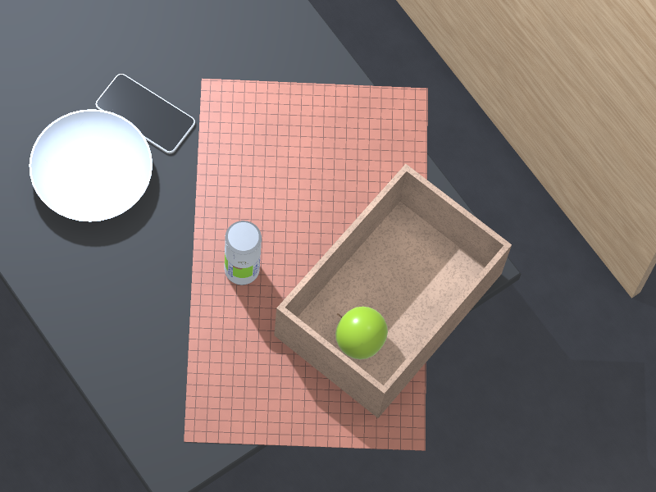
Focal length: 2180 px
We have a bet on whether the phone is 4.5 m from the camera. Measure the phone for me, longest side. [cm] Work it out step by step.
Distance from the camera ~ 337.7 cm
Edge pixels: (106, 88), (183, 138)
Size in pixels = sqrt((183 - 106)**2 + (138 - 88)**2) = 92 px
Physical size = distance from the camera * size in pixels / focal length = 337.7 * 92 / 2180 = 14.3 cm
